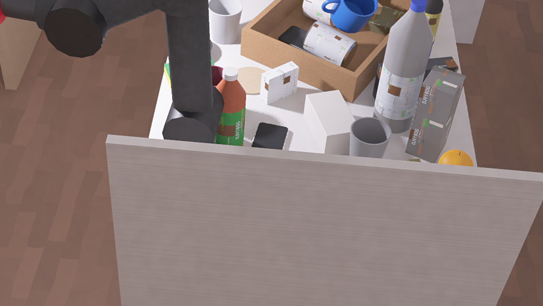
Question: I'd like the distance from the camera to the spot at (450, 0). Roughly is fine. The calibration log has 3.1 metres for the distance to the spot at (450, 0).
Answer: 3.1 metres

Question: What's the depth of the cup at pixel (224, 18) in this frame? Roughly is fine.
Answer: approximately 1.8 metres

